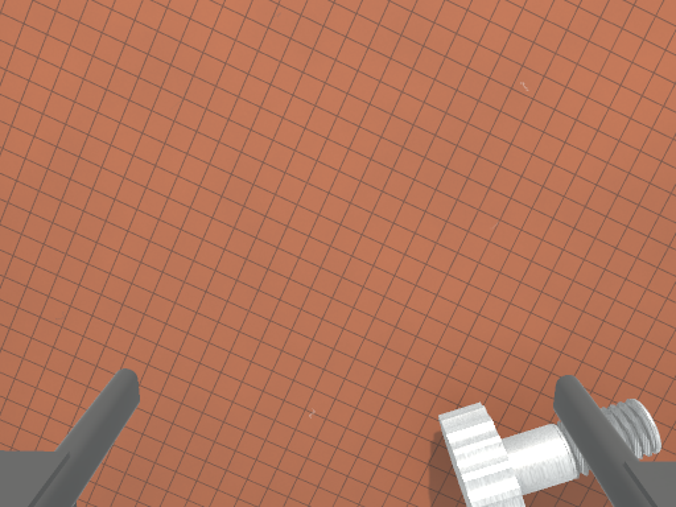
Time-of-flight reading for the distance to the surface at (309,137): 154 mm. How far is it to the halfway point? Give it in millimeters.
77 mm
